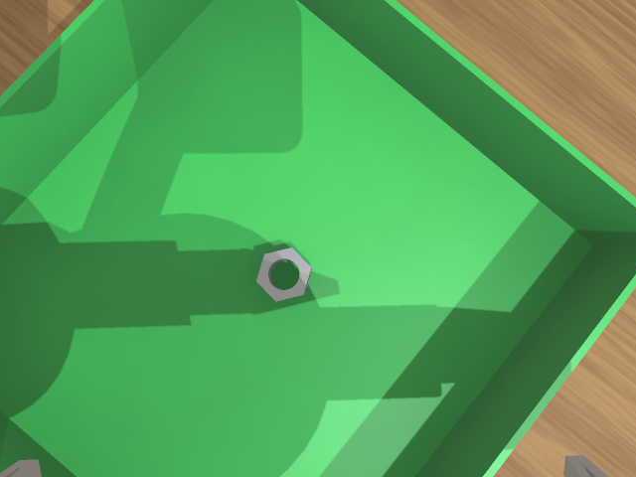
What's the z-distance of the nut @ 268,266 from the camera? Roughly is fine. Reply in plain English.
The distance from the camera to the nut @ 268,266 is 17 cm.
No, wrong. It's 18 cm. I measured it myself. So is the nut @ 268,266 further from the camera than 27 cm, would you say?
nope
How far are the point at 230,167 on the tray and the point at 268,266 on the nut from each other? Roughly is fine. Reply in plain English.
Going straight from the point at 230,167 on the tray to the point at 268,266 on the nut covers 4 cm.
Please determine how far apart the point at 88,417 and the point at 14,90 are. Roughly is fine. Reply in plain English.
Measured point to point, the point at 88,417 and the point at 14,90 are 11 cm apart.
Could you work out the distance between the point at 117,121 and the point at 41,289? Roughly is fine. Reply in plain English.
Going straight from the point at 117,121 to the point at 41,289 covers 6 cm.
